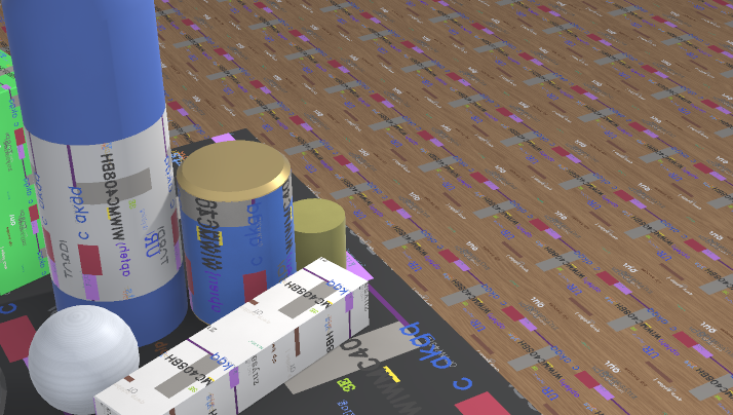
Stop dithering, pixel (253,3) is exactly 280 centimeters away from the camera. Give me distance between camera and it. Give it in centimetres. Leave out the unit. 280
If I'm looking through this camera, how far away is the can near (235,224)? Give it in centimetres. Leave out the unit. 79.3
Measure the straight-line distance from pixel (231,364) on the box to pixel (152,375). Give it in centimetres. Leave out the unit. 4.7
